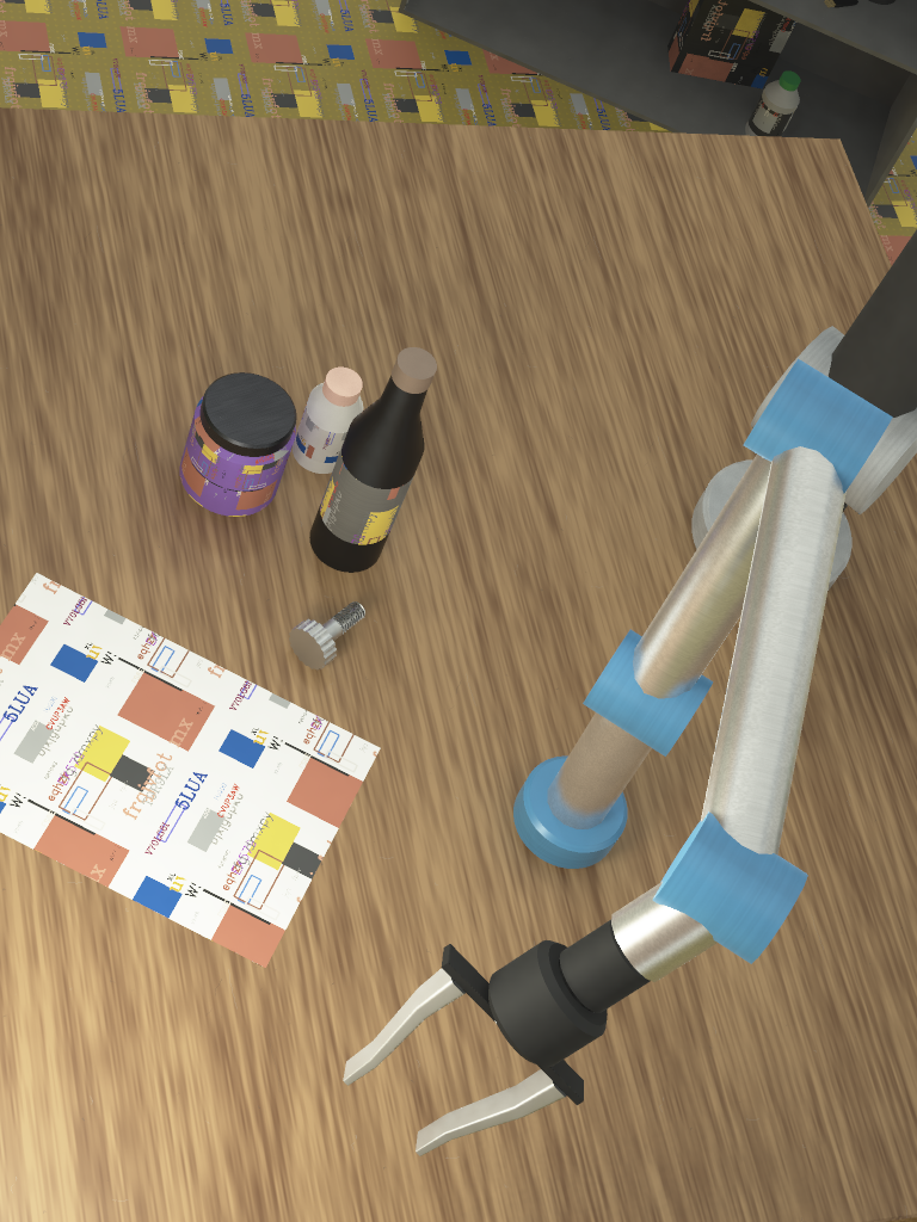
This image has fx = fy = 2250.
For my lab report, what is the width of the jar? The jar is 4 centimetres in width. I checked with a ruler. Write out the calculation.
True size ~ 4.0 cm (from the question)
There's nothing to calculate: the width is 4.0 cm.
